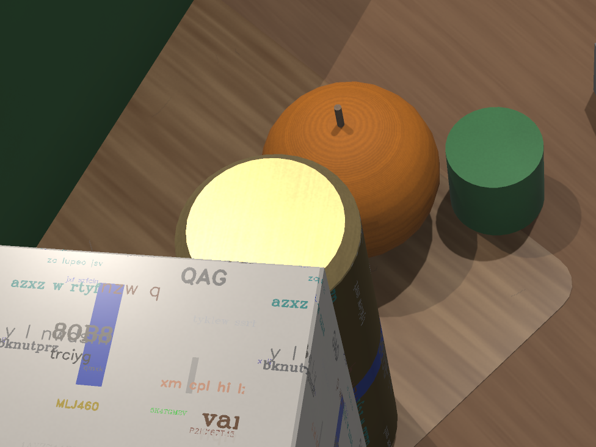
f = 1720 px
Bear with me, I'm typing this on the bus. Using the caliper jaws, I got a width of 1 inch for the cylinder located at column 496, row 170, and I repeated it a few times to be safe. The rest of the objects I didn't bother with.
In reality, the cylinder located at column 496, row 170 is 1 inch wide.
